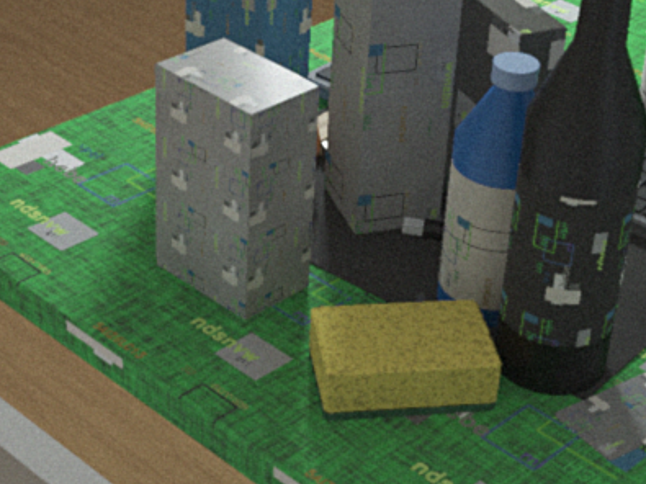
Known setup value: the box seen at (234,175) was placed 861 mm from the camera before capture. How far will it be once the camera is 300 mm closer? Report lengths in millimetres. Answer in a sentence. That would be 561 mm.
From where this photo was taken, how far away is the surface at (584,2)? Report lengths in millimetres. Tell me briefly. Depth: 761 mm.
